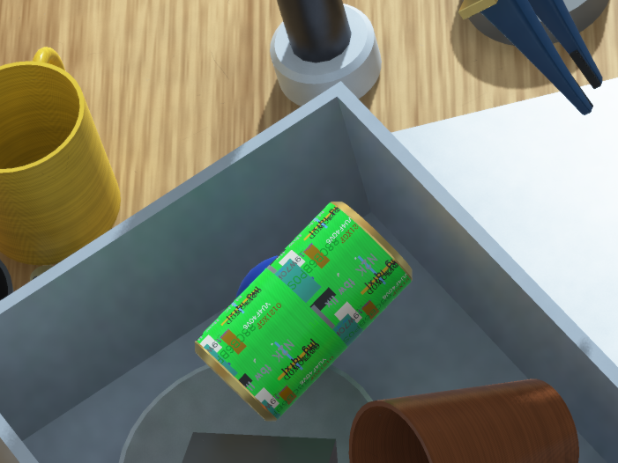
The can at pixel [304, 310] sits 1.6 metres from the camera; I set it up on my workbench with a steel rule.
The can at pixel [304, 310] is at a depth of 1.6 metres.
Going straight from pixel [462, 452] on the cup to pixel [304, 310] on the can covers 0.13 metres.
